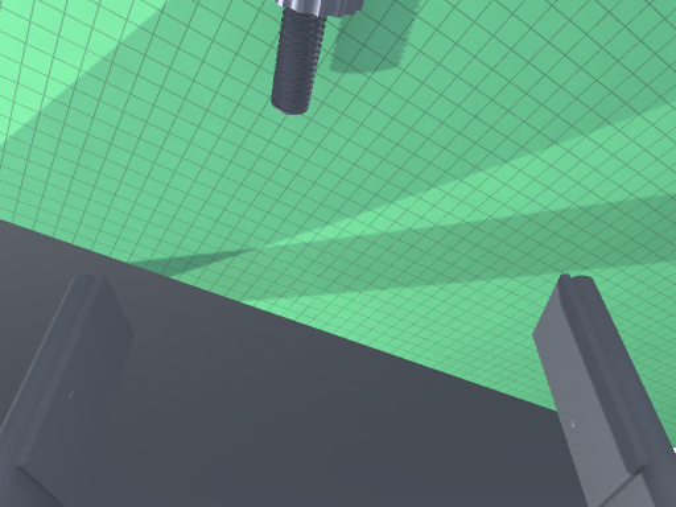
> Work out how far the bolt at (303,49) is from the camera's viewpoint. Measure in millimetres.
Measured from the camera, the bolt at (303,49) is 228 mm away.
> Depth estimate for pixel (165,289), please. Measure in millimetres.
Along the camera's viewing axis, pixel (165,289) is 1511 mm out.
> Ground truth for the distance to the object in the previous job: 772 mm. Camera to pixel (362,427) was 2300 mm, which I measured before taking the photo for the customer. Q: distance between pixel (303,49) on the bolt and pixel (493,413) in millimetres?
The Euclidean distance from pixel (303,49) on the bolt to pixel (493,413) measures 2245 mm.
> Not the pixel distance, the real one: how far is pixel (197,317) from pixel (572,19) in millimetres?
Between pixel (197,317) and pixel (572,19), the distance is 1536 mm.
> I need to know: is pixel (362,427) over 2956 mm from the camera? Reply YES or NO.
NO
